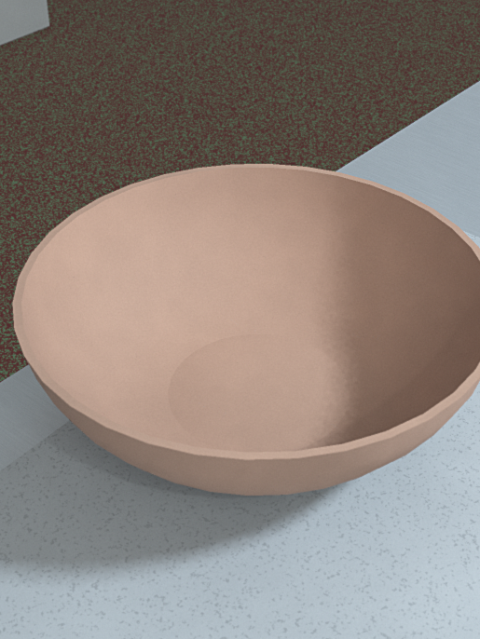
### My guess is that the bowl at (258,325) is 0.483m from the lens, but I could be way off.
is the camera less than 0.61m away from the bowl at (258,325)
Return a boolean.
True

